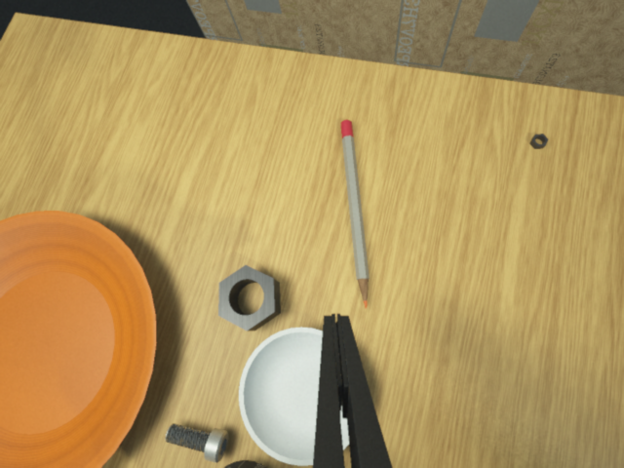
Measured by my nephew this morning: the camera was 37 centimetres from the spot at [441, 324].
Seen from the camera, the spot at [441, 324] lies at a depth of 37 centimetres.
